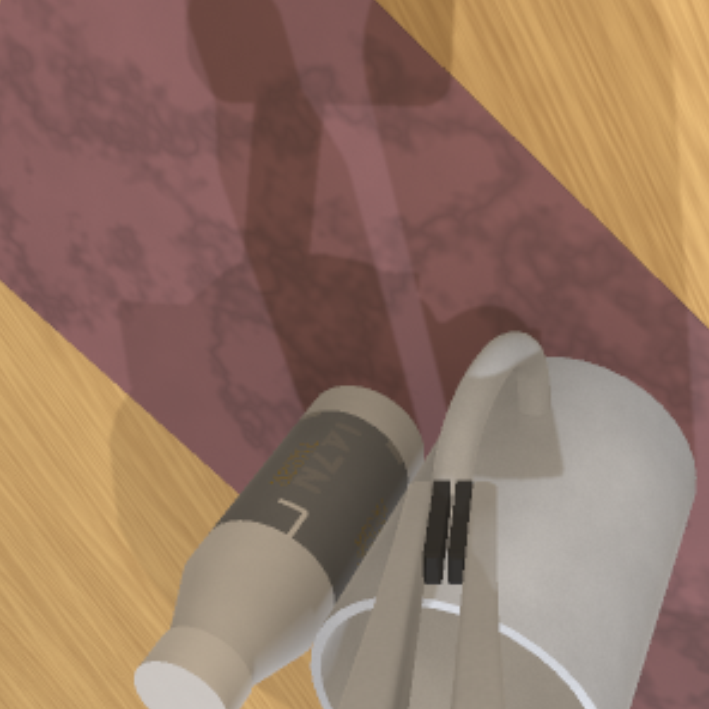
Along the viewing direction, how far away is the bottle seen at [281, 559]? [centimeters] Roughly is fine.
The depth is 34 centimeters.
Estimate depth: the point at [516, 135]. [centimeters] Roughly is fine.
32 centimeters, roughly.
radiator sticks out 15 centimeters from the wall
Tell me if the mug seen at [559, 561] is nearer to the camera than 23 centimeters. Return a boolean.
False
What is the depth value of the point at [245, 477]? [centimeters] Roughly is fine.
The depth is 46 centimeters.
